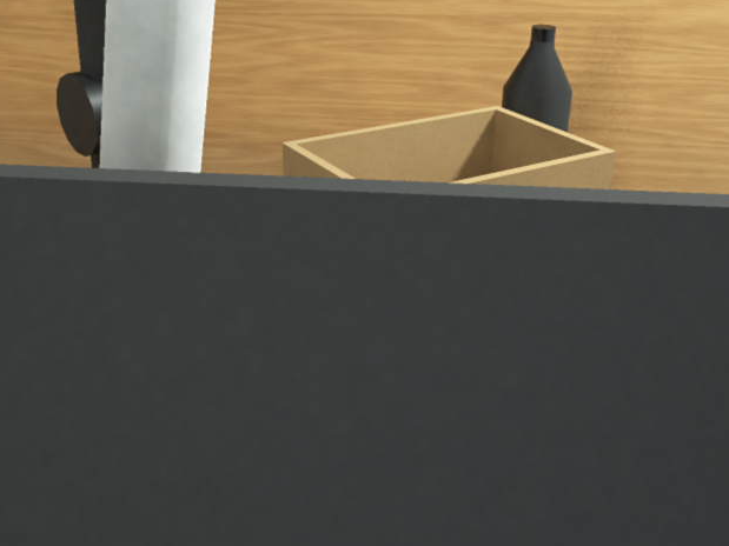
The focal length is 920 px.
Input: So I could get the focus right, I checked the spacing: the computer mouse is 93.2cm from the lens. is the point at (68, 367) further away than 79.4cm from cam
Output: no
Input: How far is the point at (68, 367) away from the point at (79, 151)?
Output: 69.6cm
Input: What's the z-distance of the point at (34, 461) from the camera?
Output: 61cm
